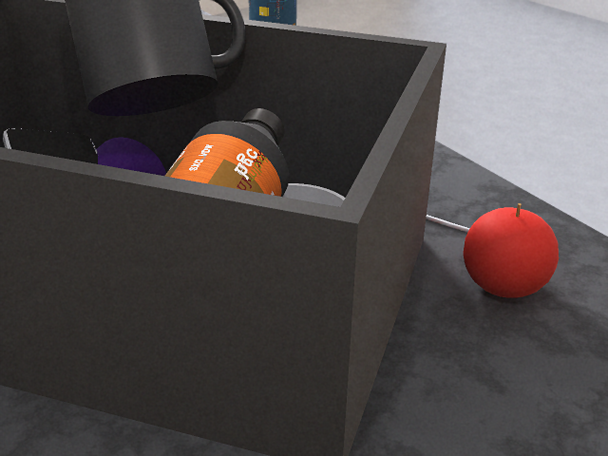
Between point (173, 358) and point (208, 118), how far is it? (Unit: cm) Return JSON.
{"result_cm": 26}
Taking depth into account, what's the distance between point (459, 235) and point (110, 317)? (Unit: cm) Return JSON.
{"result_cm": 33}
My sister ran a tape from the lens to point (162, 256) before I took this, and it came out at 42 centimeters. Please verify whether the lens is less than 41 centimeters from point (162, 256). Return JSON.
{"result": false}
